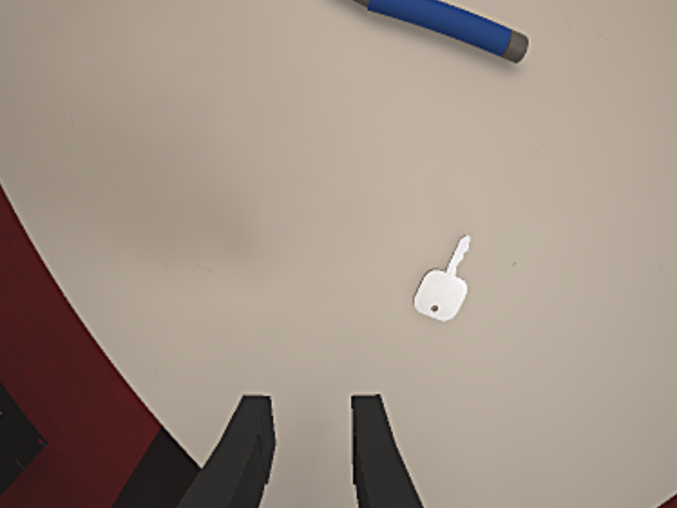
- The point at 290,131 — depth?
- Approximately 20.2 cm
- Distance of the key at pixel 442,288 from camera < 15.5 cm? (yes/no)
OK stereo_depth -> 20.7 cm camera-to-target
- No
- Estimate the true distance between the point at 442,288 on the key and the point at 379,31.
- Approximately 13.1 cm
